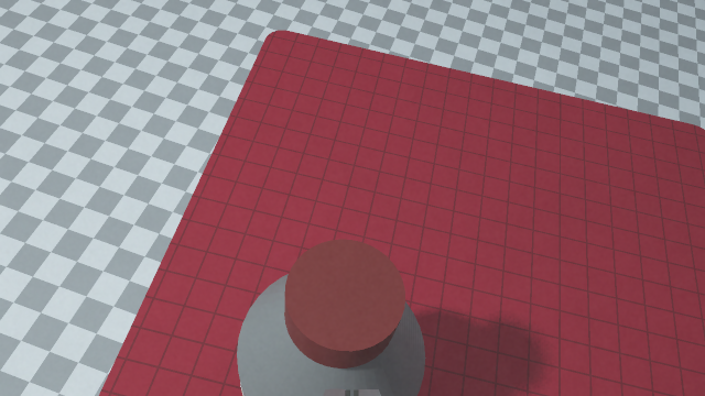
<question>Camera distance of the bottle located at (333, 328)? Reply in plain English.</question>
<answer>Around 134 mm.</answer>
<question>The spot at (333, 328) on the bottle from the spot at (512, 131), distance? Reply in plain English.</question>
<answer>Roughly 263 mm.</answer>
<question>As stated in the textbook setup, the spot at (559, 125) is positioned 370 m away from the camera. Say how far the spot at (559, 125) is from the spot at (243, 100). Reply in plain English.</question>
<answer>My estimate is 204 mm.</answer>
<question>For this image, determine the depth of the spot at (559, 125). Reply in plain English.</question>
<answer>About 370 mm, going by the photo. Is 370 m a typo?</answer>
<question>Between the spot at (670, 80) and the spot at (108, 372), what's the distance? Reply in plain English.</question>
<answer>About 406 mm, straight-line.</answer>
